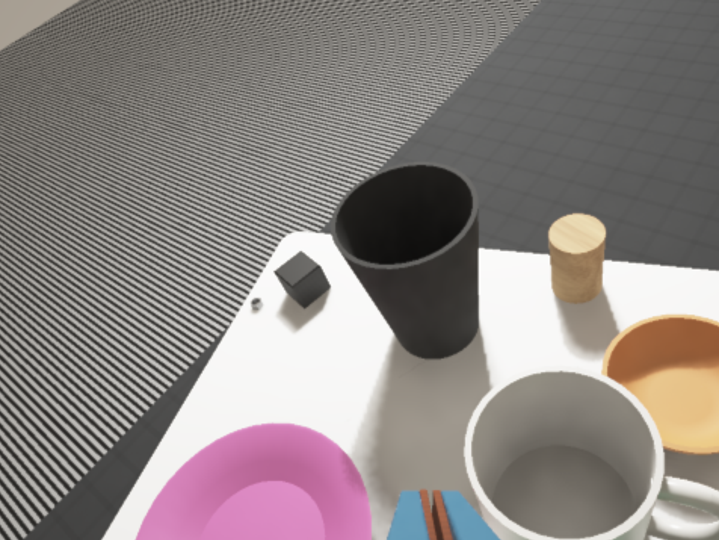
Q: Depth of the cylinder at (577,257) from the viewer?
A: The cylinder at (577,257) has a depth from the camera of 35.3 cm.
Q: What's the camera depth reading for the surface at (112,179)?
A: The surface at (112,179) has a depth from the camera of 258.5 cm.
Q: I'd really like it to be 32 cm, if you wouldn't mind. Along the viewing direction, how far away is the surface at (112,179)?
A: The surface at (112,179) has a depth from the camera of 258.5 cm.
